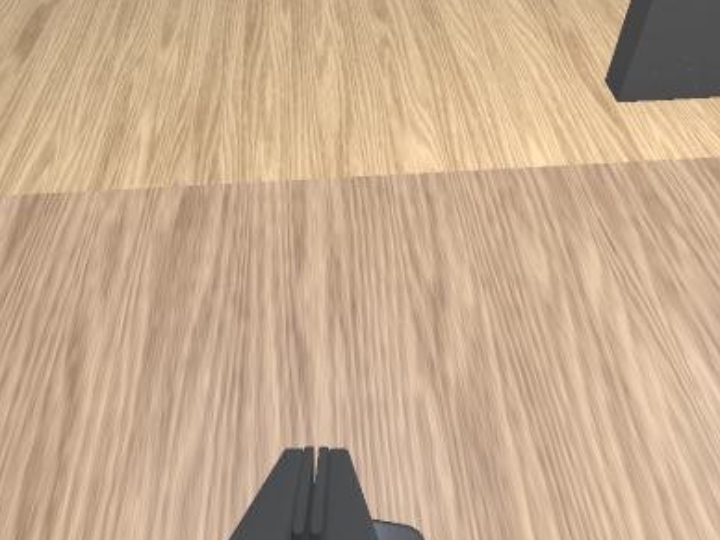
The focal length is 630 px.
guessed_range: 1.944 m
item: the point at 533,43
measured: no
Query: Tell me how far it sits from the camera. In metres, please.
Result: 2.269
